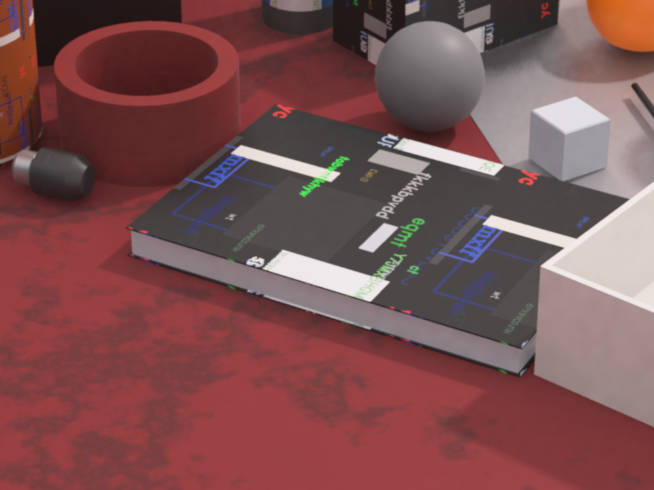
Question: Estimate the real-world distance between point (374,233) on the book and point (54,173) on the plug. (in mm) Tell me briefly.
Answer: About 171 mm apart.

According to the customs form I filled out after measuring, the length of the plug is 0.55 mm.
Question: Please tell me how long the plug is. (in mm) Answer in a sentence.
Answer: That 0.55 mm doesn't fit this picture. I'd estimate 43 mm.

